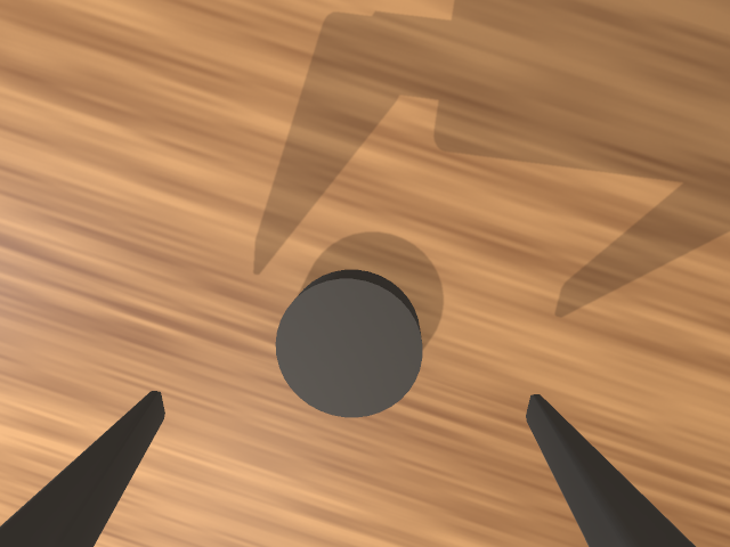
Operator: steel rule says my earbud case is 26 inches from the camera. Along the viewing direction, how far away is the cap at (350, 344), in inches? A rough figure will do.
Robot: 6
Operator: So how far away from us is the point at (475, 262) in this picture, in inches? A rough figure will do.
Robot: 6
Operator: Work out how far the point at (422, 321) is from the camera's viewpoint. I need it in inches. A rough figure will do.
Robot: 6
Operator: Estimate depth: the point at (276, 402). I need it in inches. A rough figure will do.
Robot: 7
